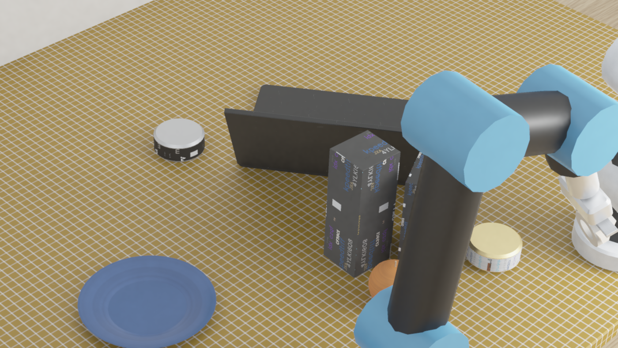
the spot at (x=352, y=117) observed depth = 2.3 meters
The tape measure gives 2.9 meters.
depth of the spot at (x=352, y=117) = 2.9 meters
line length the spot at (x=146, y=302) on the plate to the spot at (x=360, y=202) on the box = 0.4 meters
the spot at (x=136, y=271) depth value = 2.5 meters
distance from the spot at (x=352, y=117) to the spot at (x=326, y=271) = 0.5 meters
